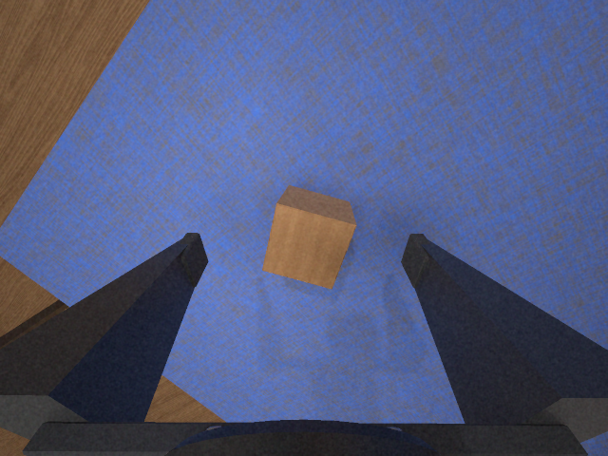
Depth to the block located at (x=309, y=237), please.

14 cm

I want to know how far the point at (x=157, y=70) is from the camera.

15 cm

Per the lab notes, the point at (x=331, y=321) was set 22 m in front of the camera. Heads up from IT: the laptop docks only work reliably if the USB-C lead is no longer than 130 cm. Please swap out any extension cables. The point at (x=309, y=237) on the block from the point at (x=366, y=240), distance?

7 cm

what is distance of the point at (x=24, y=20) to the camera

84 cm

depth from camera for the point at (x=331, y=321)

It looks closer to 22 cm, so I'd double-check that 22 m.

